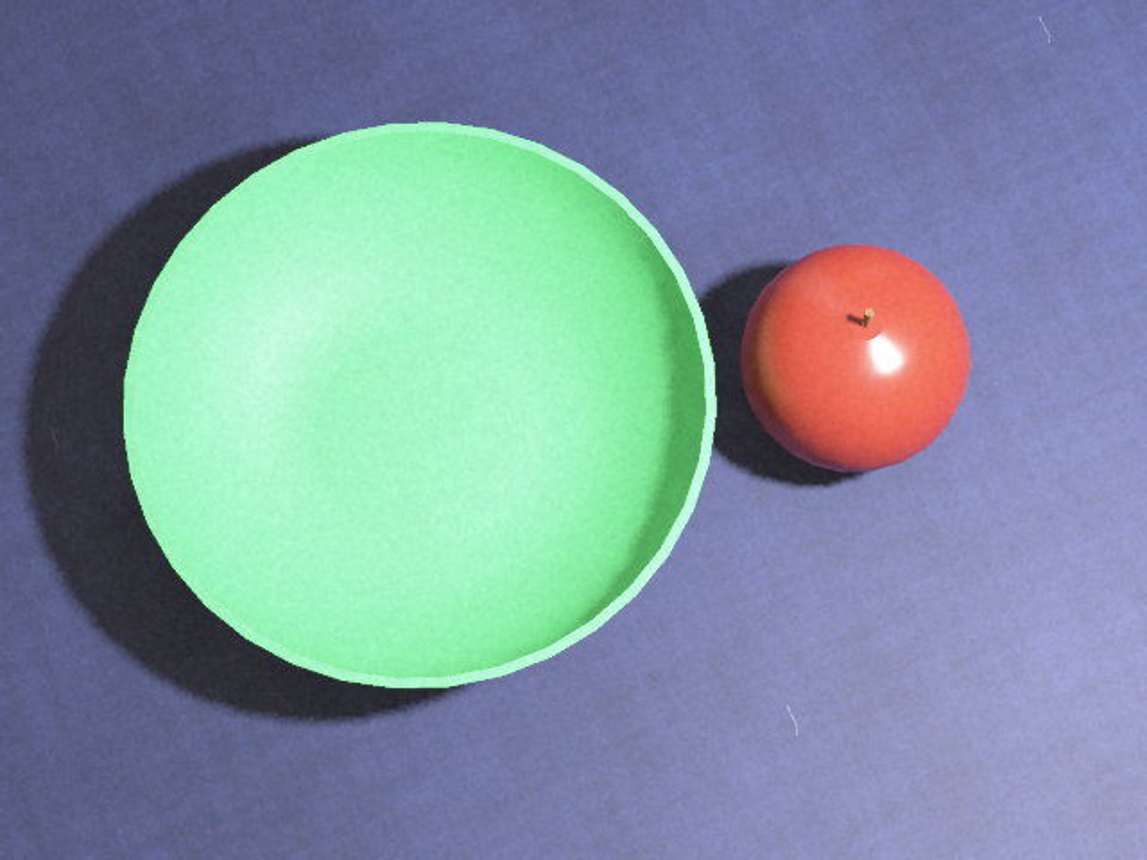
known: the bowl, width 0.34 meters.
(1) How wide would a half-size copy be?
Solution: It works out to 0.17 meters.
